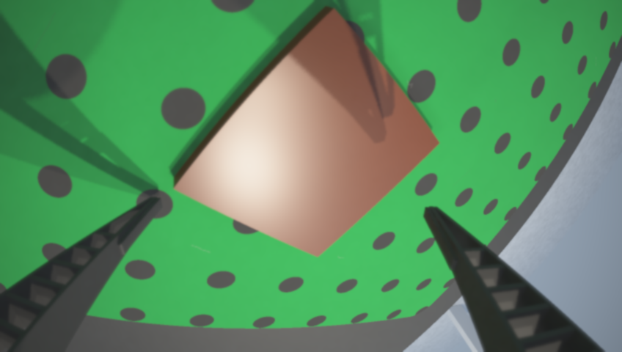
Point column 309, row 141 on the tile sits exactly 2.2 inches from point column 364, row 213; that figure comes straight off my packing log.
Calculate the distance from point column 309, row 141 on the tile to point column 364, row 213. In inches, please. 2.2 inches
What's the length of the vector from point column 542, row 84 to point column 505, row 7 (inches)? about 2.8 inches
